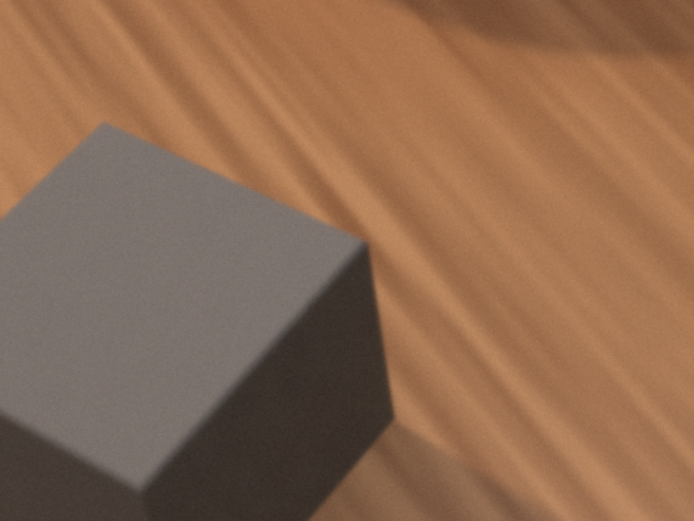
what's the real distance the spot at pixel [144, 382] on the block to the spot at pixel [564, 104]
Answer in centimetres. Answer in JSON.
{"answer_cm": 8.1}
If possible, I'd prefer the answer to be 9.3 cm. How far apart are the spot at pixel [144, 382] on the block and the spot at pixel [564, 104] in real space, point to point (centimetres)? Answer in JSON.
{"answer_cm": 8.1}
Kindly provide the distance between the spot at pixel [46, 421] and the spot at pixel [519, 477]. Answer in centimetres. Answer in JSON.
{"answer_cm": 5.2}
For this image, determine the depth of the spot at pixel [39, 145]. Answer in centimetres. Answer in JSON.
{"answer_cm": 26.7}
